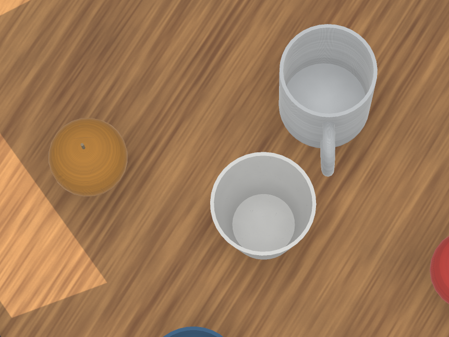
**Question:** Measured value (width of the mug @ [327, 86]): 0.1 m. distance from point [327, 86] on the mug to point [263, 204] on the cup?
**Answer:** 0.15 m

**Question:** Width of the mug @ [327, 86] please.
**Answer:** 0.1 m

